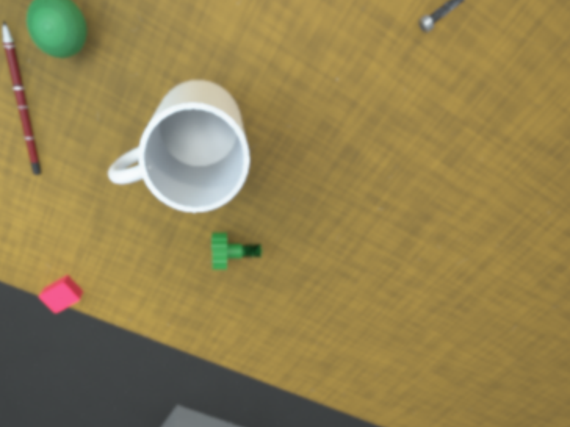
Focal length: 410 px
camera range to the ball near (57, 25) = 29 cm
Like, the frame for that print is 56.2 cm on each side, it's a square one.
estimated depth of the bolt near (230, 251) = 40.6 cm
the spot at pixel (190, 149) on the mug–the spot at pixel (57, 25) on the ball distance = 13.9 cm
